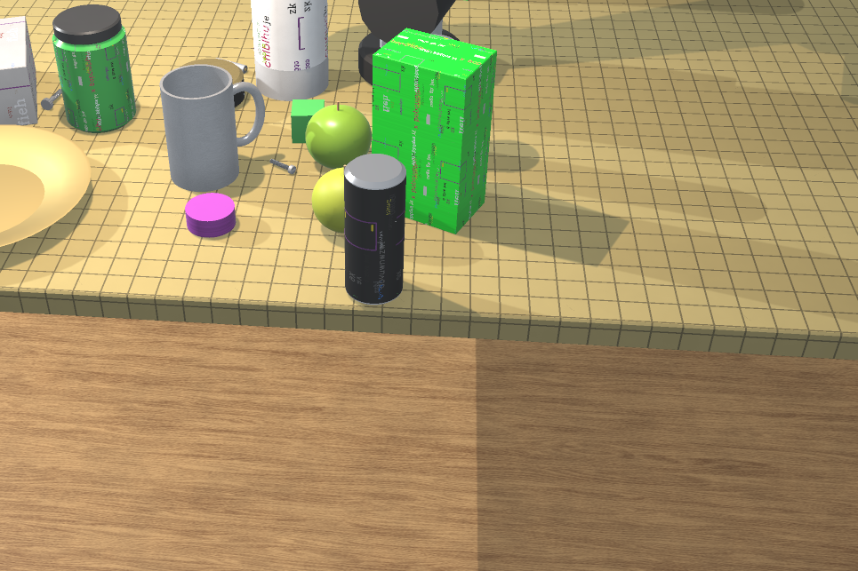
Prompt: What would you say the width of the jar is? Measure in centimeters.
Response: 7.8 cm

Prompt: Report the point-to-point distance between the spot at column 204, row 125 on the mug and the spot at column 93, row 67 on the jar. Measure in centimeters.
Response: 17.6 cm

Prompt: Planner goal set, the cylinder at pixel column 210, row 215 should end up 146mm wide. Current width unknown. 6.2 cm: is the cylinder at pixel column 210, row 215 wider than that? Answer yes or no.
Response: No

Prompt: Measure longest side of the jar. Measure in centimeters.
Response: 14.1 cm

